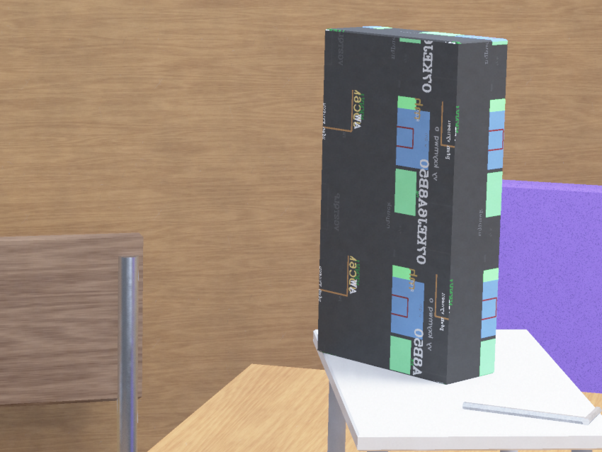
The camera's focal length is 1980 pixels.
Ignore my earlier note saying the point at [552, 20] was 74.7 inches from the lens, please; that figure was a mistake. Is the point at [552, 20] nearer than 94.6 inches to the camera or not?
No
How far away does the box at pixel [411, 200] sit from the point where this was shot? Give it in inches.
39.1 inches
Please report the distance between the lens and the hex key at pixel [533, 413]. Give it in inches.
36.8 inches
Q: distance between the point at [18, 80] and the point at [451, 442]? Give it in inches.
78.6 inches
